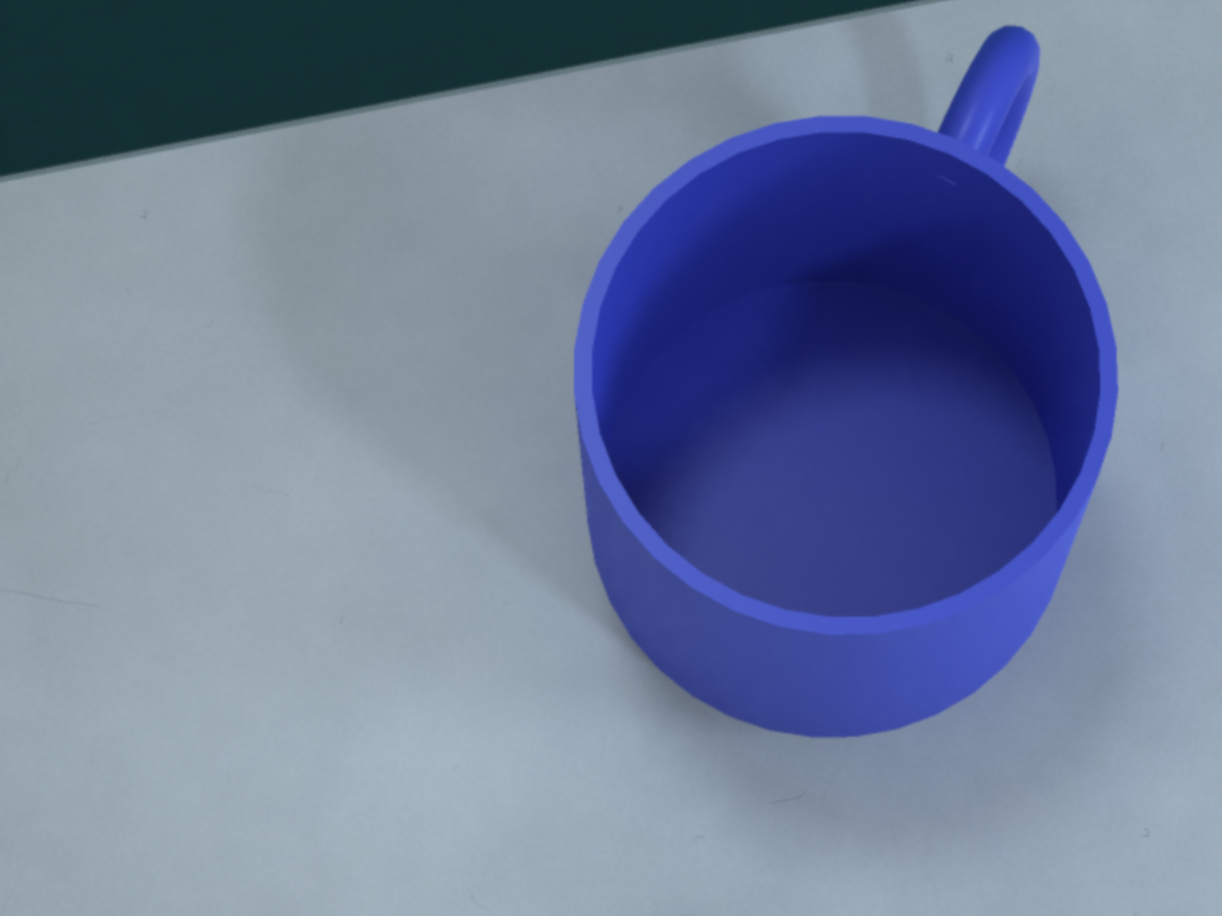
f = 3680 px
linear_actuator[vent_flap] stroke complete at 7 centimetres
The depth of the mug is 69.7 centimetres.
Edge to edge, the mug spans 9.2 centimetres.
